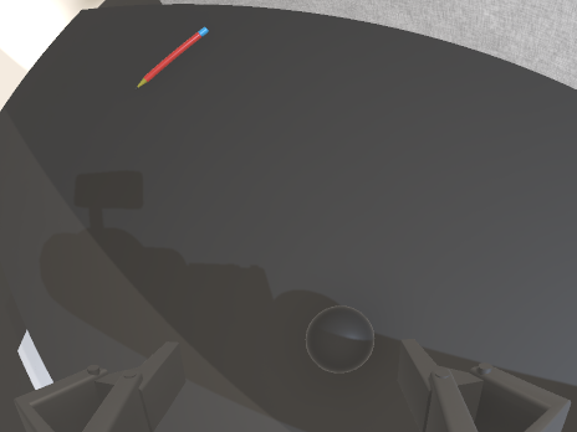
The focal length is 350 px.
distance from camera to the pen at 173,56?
The camera is 42.4 centimeters from the pen at 173,56.
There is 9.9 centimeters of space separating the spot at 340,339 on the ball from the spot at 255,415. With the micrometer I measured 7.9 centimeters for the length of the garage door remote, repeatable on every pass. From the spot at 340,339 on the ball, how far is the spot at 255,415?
Straight line: 9.9 centimeters.
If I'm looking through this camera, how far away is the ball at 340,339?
It's 18.5 centimeters away.
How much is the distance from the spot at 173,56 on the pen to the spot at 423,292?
Straight line: 41.9 centimeters.
